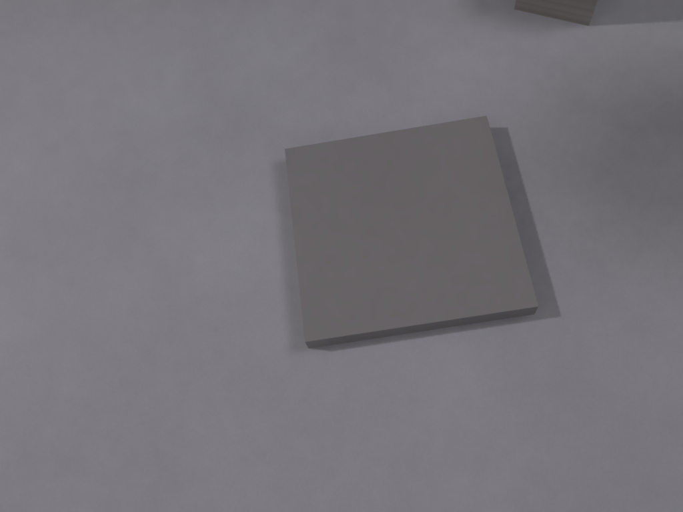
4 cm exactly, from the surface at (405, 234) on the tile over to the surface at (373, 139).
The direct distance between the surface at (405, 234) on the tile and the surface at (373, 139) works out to 4 cm.
